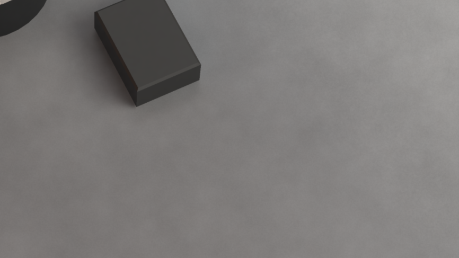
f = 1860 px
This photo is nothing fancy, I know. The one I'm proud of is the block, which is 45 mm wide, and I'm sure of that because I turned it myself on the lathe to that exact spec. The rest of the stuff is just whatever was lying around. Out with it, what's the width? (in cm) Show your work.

Real size ≈ 4.5 cm, as given
There's nothing to calculate: the width is 4.5 cm.
